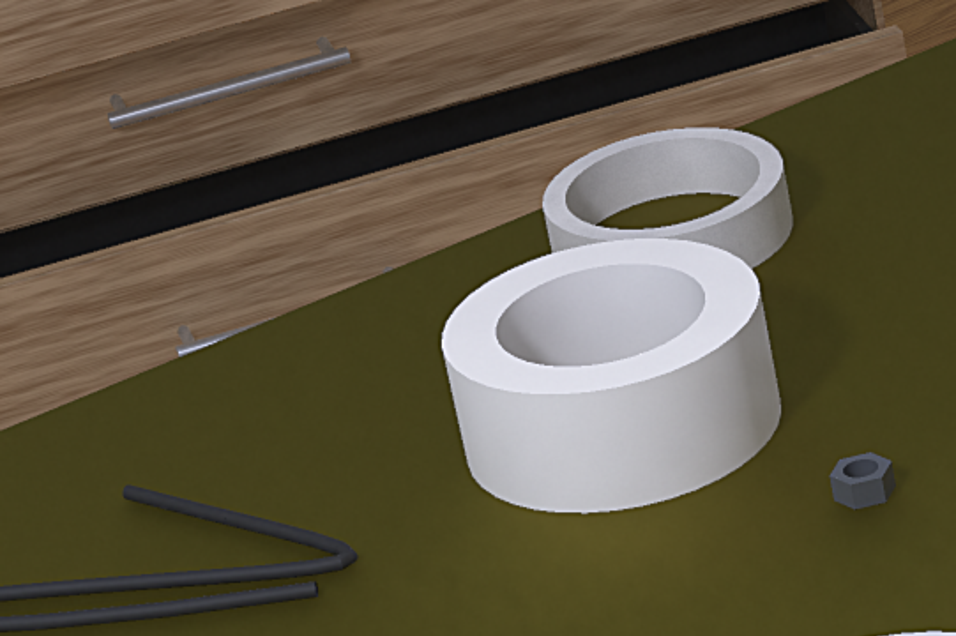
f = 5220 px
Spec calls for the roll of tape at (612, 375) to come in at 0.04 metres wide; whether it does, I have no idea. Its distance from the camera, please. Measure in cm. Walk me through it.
Actual size ~ 11.3 cm
Edges: (454, 405), (769, 346)
Apparent size = sqrt((769 - 454)**2 + (405 - 346)**2) = 320 px
Depth = focal length * actual size / apparent size = 5220 * 11.3 / 320 = 184.3 cm
